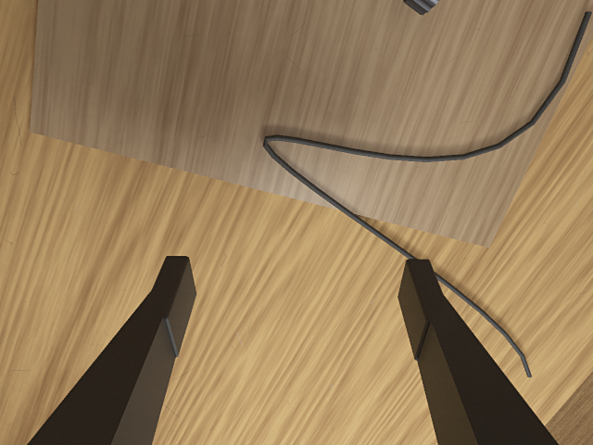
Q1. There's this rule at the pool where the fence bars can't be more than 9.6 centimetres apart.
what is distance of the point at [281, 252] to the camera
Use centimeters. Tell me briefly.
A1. 24.2 centimetres or so.

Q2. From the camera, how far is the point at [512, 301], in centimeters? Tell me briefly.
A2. 27.2 centimetres or so.

